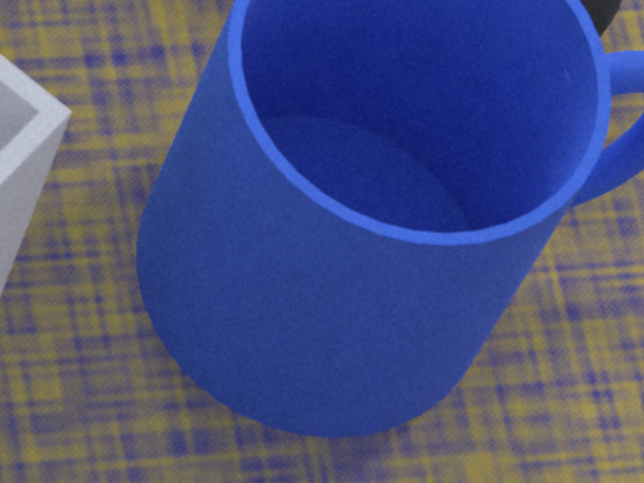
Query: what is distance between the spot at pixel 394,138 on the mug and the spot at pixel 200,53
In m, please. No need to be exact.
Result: about 0.05 m
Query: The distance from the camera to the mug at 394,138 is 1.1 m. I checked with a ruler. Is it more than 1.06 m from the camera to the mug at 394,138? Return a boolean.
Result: true
